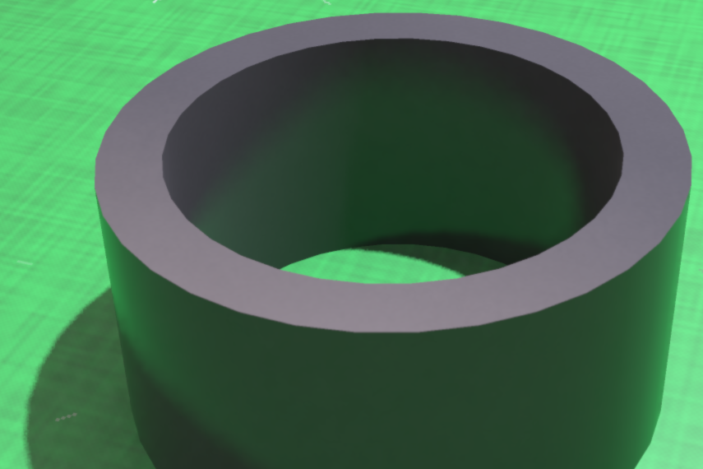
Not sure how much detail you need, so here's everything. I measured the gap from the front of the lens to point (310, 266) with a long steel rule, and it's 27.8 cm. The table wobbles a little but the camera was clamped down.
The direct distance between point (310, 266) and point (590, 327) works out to 9.3 cm.
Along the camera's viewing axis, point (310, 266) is 27.8 cm out.
